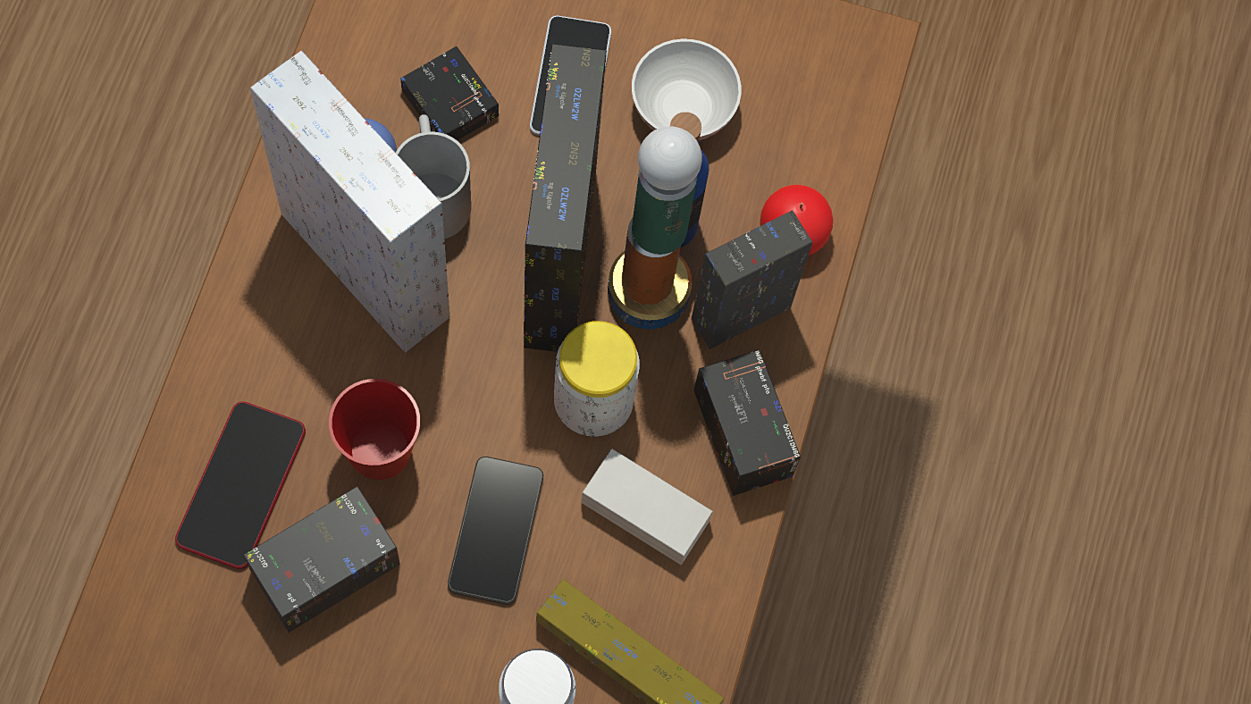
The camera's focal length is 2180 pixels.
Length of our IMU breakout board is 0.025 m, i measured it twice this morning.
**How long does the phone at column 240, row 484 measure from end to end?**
0.16 m.

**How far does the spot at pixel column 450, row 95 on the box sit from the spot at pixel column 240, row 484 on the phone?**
0.46 m.

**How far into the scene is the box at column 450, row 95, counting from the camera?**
2.28 m.

